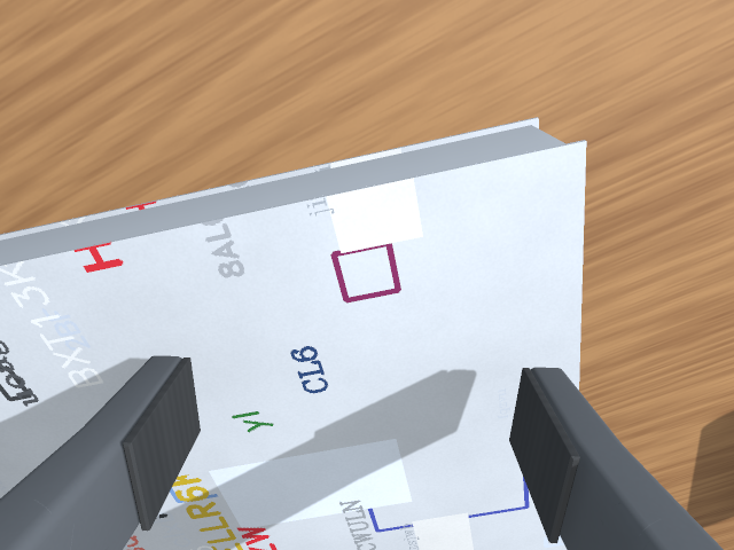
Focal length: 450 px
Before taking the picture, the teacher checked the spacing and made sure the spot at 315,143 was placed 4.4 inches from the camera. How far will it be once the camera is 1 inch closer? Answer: 3.4 inches.
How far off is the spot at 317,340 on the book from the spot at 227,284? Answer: 1 inch.
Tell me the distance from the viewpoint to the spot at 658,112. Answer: 4.4 inches.
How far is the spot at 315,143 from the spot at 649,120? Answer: 3.3 inches.
